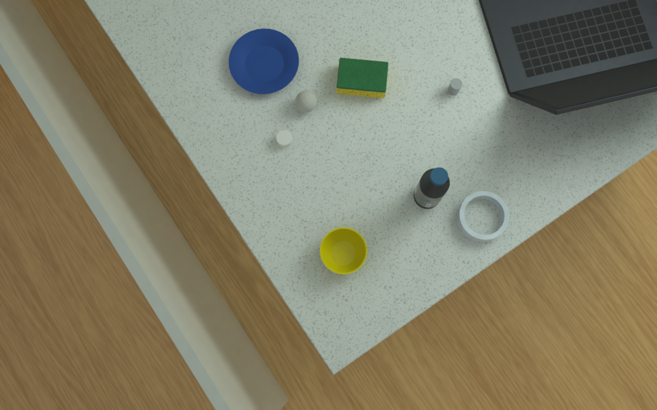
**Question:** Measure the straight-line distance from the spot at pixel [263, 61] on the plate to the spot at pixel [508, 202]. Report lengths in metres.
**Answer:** around 0.56 metres

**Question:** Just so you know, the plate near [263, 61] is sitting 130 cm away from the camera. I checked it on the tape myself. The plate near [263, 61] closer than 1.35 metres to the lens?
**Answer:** yes

